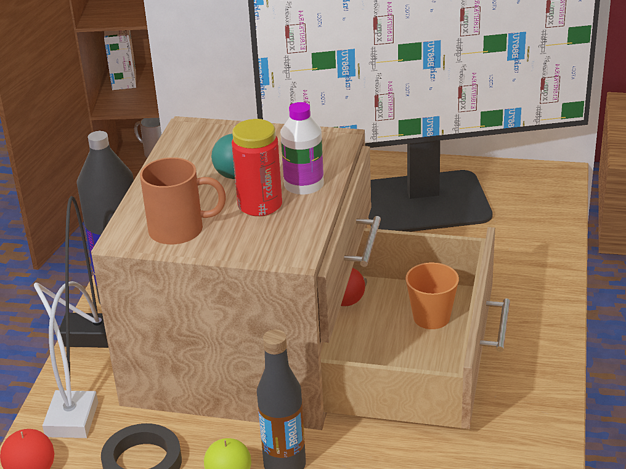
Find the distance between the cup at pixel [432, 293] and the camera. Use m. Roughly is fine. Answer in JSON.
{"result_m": 1.9}
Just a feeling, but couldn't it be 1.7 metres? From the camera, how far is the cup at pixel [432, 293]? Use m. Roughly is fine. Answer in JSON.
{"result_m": 1.9}
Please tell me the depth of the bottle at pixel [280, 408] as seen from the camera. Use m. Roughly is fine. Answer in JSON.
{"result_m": 1.6}
